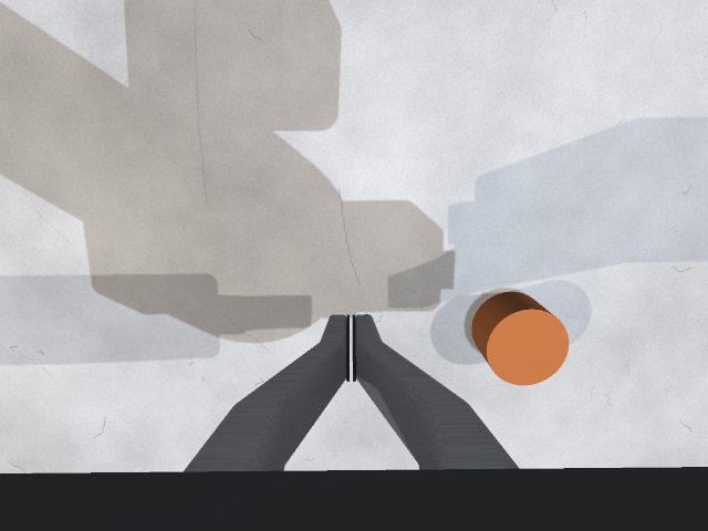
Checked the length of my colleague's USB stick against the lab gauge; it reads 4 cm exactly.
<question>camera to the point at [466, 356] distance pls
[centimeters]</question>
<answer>19.2 cm.</answer>
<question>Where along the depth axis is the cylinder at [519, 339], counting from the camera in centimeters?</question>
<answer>16.8 cm.</answer>
